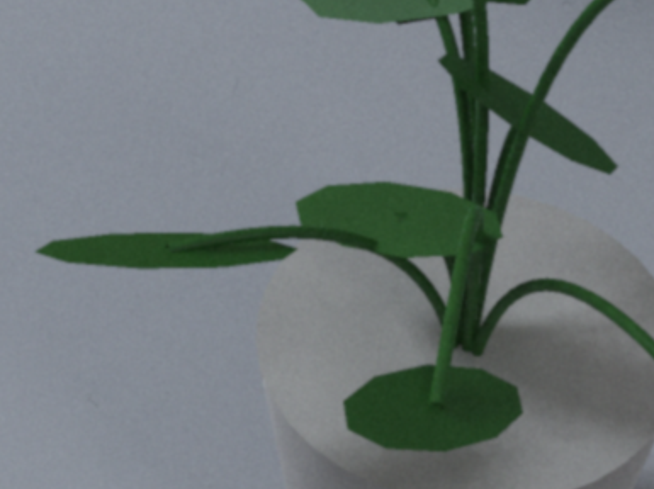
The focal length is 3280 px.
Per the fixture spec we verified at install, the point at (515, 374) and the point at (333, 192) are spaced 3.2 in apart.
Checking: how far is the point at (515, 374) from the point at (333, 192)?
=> Straight line: 3.2 in.
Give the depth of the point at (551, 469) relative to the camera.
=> That's 38.9 in.
